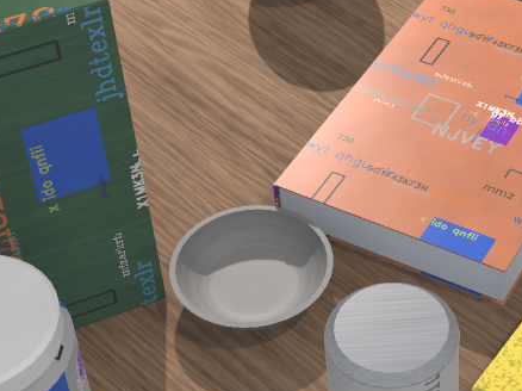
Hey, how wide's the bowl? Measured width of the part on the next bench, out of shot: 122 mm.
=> About 82 mm.
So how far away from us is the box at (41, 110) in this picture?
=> About 685 mm.
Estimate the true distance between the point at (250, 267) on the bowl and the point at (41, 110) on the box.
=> About 165 mm.
